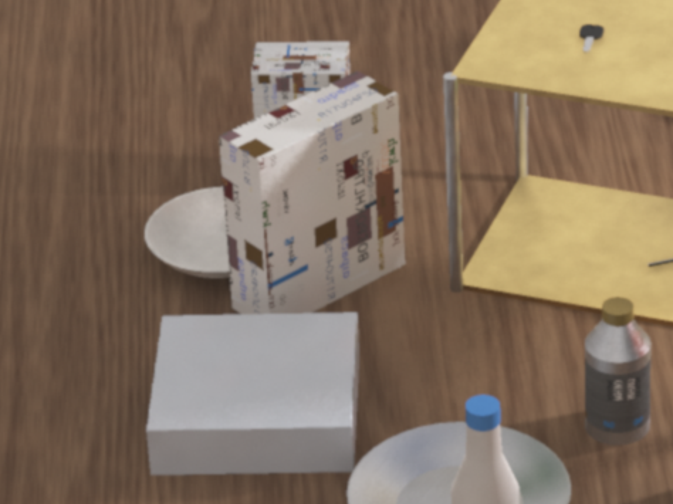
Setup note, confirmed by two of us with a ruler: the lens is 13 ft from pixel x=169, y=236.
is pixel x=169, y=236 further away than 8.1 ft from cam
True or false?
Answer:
True
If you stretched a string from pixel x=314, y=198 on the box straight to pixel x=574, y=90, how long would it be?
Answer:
1.1 ft
